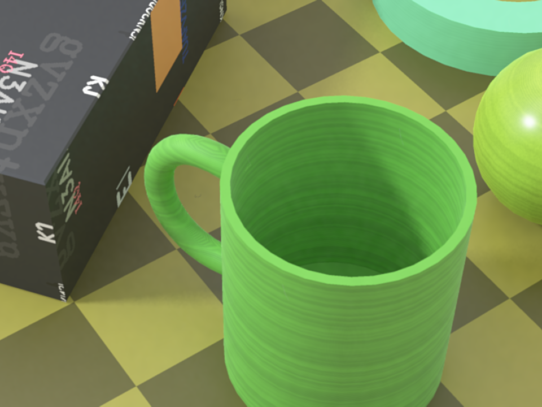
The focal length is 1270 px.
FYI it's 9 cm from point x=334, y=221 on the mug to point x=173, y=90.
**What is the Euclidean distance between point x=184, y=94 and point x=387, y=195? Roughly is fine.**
About 11 cm.

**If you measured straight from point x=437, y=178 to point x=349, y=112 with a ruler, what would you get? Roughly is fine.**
About 3 cm.

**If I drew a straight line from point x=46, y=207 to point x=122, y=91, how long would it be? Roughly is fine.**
About 5 cm.

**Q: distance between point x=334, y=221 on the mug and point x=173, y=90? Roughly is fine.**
9 cm.

